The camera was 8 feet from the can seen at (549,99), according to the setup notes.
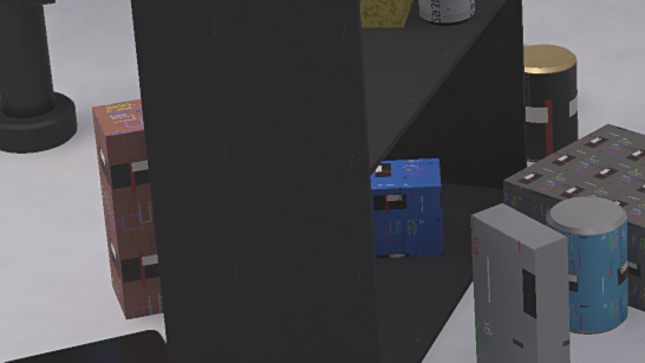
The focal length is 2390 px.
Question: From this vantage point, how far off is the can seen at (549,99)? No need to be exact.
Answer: 8 feet

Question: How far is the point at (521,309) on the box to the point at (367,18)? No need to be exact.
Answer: 1 foot

